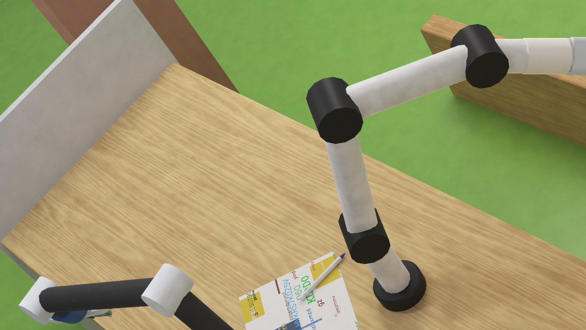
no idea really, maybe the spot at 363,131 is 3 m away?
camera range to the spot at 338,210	2.32 m
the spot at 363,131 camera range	3.82 m
